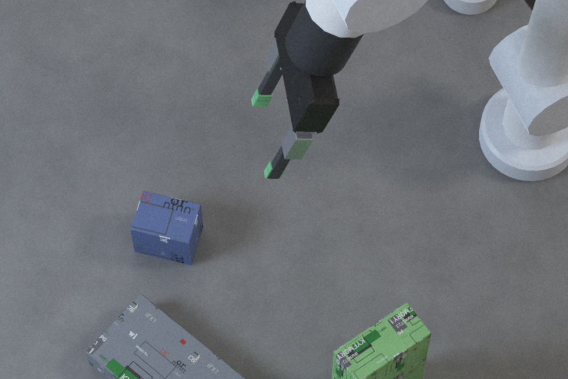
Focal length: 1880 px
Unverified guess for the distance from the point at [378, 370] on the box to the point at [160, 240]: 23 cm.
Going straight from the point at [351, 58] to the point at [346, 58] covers 49 cm.
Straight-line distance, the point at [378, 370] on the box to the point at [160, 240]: 32 cm.
